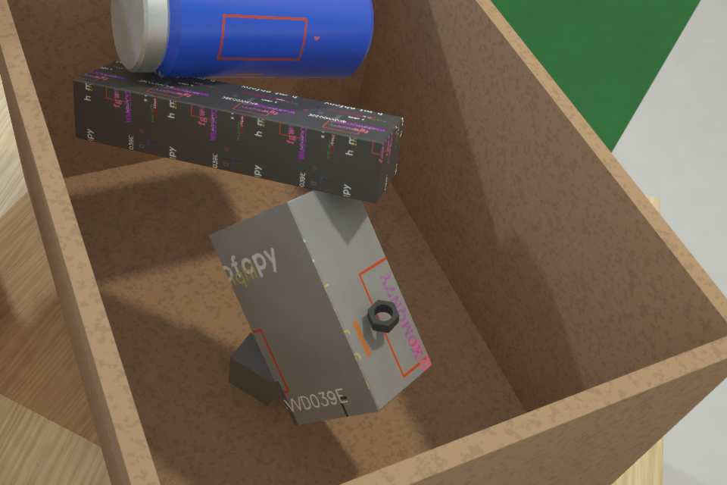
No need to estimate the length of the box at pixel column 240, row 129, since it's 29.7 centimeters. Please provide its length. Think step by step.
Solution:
True size = 29.7 cm (from the question)
No estimate is needed, so the answer is 29.7 cm.
